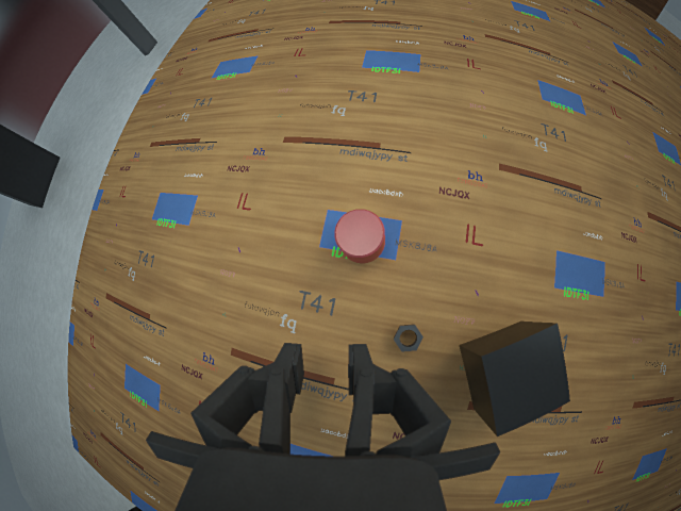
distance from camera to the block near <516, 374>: 0.115 m
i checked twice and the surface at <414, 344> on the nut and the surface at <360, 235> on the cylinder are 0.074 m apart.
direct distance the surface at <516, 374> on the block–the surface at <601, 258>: 0.135 m
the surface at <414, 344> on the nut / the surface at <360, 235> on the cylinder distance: 0.074 m
